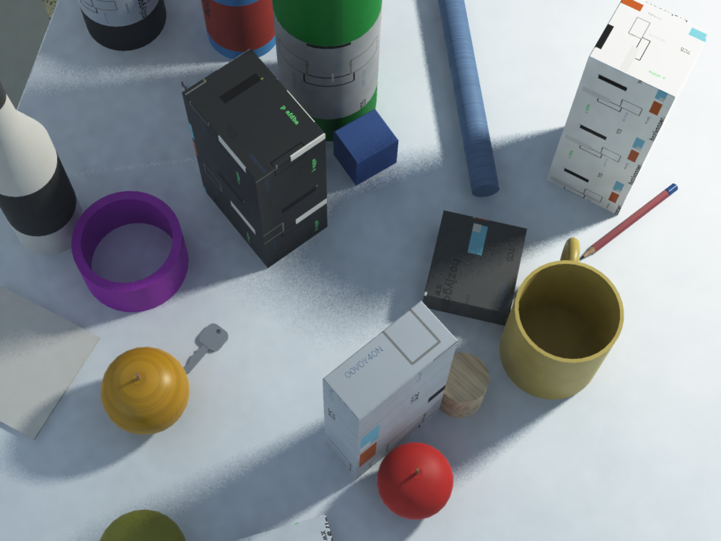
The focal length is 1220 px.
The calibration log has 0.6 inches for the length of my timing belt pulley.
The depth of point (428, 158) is 43.3 inches.
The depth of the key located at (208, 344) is 40.3 inches.
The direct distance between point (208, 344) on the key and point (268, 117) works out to 8.4 inches.
